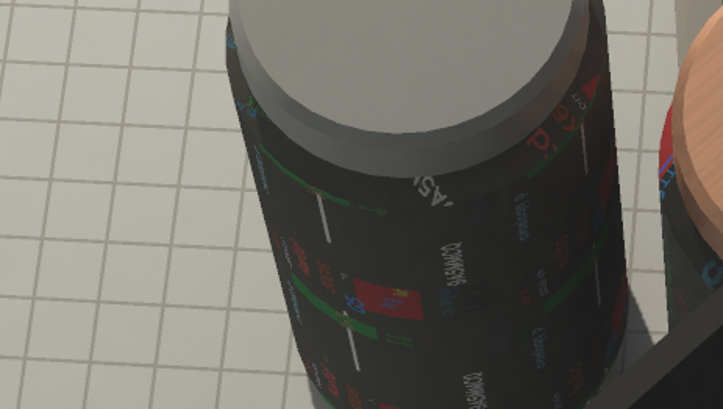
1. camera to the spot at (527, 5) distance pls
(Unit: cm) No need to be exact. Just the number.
74
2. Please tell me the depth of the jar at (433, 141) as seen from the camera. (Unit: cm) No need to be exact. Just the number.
73
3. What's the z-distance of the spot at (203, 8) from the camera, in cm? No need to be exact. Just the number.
90
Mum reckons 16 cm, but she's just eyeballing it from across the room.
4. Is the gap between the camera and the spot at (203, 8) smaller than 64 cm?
No.
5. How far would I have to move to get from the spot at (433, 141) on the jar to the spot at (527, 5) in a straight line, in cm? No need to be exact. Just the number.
3
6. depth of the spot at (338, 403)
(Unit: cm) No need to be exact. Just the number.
85
